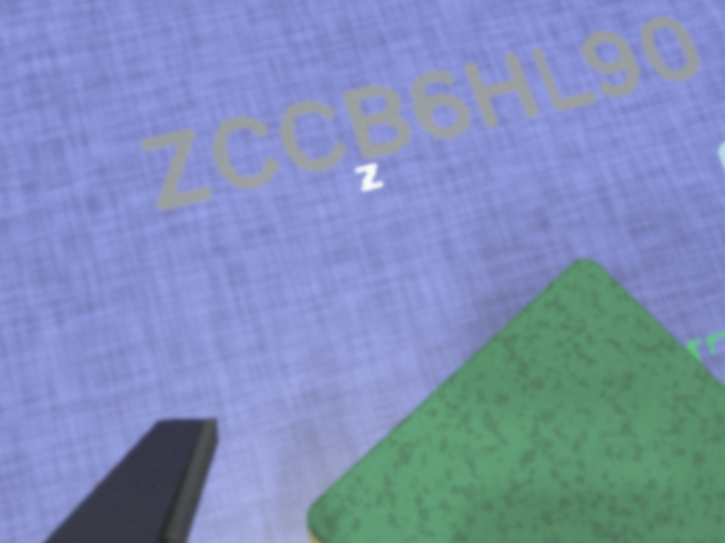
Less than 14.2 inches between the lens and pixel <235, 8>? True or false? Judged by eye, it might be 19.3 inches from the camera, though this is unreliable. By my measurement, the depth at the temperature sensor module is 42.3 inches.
True.
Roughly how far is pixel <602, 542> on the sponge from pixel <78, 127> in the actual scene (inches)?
5.5 inches.
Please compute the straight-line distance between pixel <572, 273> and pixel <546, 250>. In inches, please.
1.1 inches.
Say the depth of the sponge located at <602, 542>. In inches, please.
7.5 inches.
